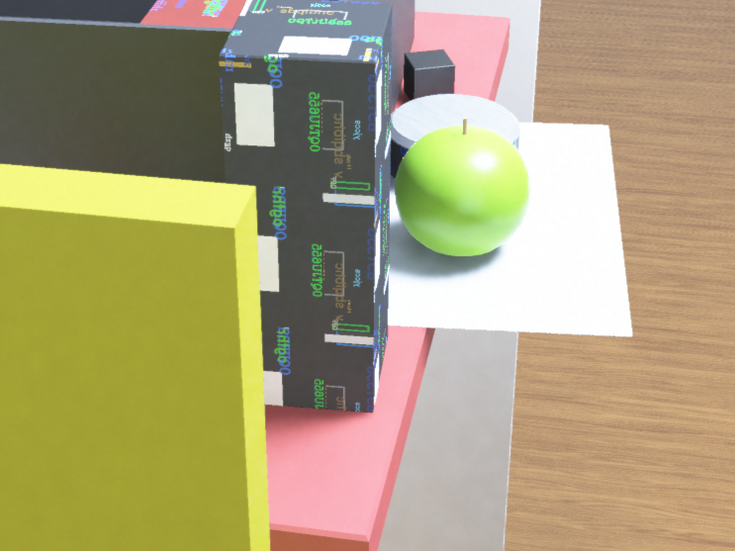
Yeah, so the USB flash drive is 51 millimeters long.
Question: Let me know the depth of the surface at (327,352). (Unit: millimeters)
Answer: 770 millimeters.

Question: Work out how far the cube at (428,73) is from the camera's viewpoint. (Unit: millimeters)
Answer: 1077 millimeters.

